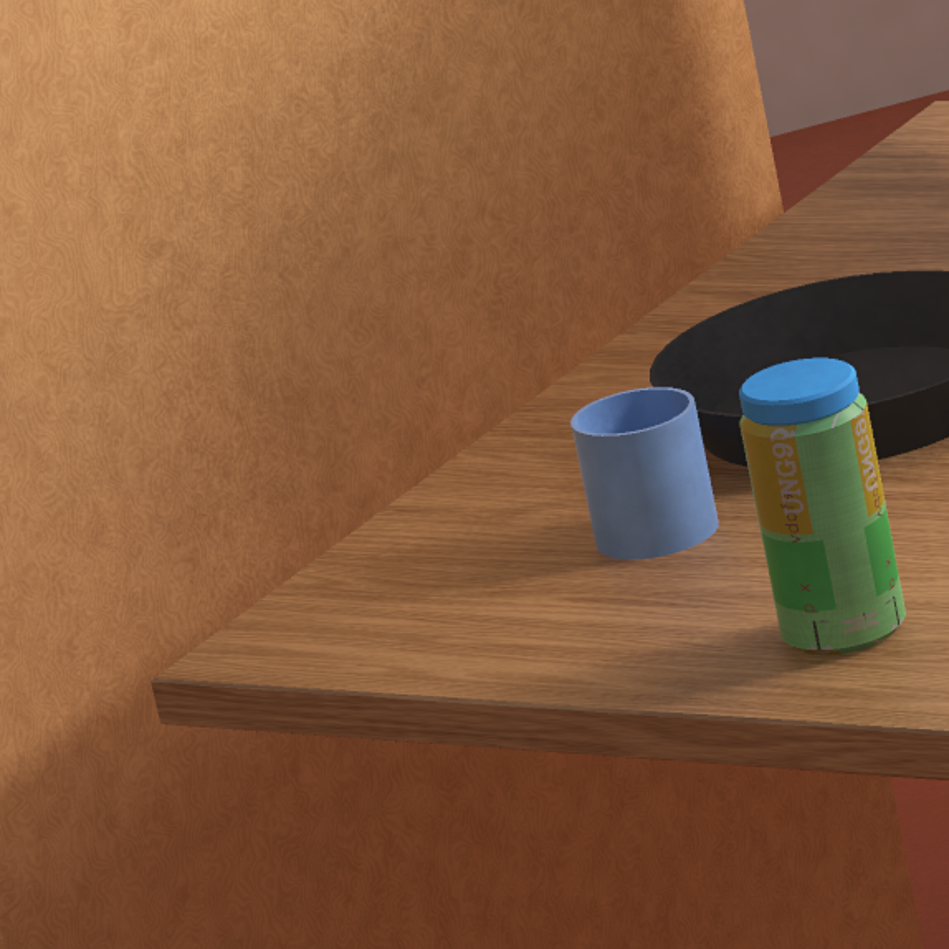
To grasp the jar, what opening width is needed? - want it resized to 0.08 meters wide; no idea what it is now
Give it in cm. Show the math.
Depth ≈ 311.0 cm
Endpoints: (757, 518), (884, 494)
Size in the image = √((884 − 757)² + (518 − 494)²) = 129 px
Focal length ≈ 5640 px
Physical size = depth × size in the image / focal length = 311.0 × 129 / 5640 = 7.1 cm
